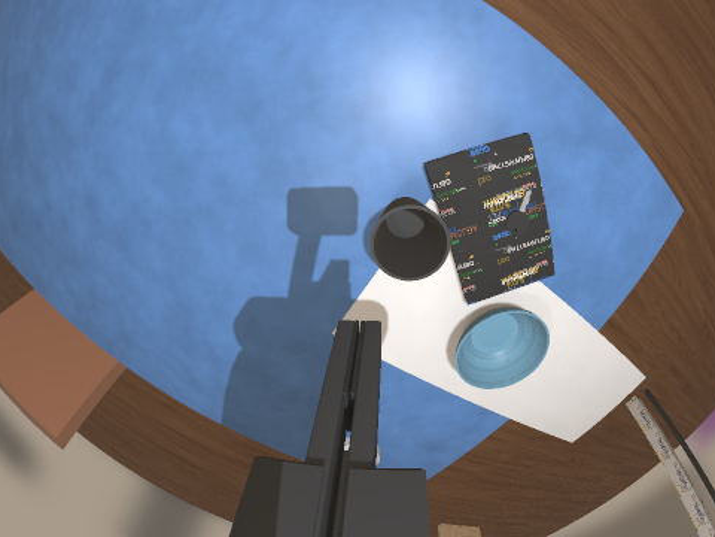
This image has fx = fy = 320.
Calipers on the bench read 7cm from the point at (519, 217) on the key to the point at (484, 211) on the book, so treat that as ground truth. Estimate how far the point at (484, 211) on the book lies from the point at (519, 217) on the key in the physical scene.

7cm

